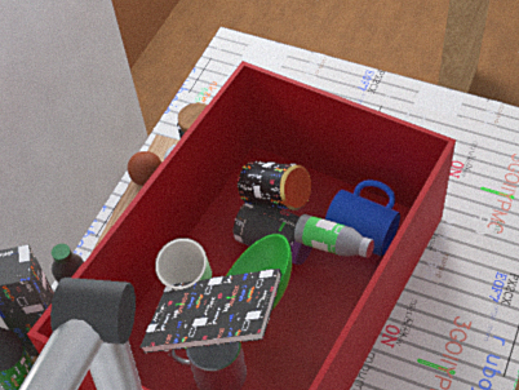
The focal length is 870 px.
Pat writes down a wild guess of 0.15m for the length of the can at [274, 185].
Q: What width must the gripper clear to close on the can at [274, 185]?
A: 0.07m
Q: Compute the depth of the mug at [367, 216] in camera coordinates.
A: 1.49m
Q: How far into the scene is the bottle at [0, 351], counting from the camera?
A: 1.28m
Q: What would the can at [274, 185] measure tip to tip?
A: 0.13m
